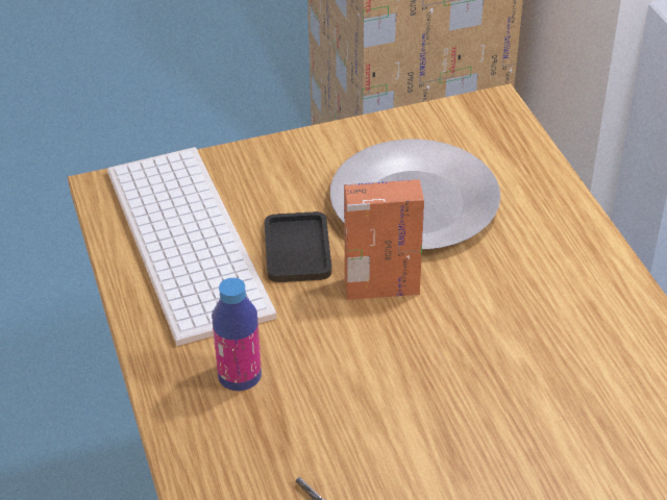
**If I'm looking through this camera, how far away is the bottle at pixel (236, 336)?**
approximately 5 feet

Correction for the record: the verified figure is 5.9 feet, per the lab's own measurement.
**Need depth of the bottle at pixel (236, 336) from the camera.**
5.9 feet

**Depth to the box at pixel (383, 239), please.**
approximately 6.3 feet

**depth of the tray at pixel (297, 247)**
approximately 6.8 feet

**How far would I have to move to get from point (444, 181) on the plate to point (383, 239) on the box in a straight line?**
approximately 1 foot

